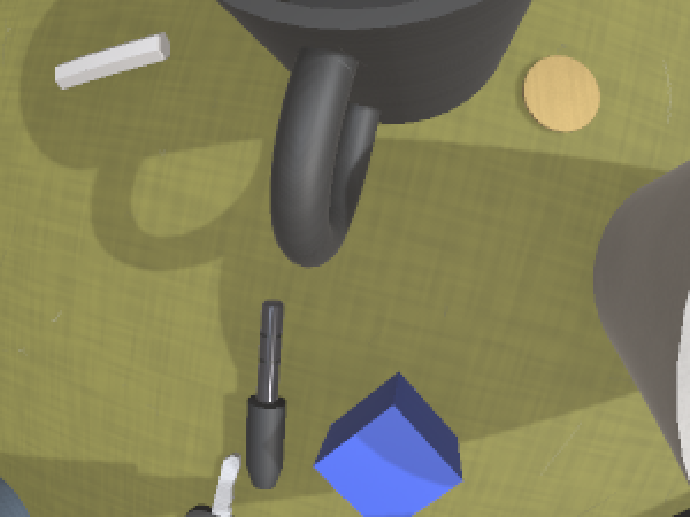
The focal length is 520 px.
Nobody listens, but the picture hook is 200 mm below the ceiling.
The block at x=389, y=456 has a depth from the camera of 123 mm.
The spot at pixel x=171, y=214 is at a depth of 154 mm.
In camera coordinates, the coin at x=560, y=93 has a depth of 132 mm.
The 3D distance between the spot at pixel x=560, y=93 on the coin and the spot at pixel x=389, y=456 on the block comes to 108 mm.
